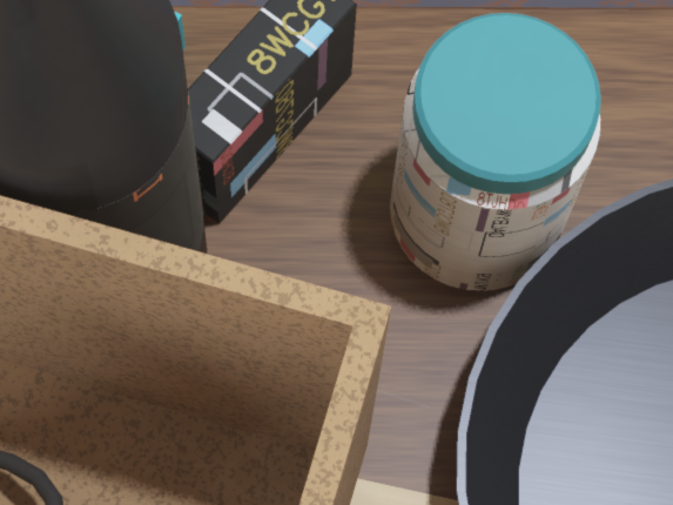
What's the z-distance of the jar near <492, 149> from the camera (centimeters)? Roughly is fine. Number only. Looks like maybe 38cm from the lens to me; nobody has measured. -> 61
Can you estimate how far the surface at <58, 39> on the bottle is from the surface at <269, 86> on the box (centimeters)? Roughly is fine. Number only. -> 19
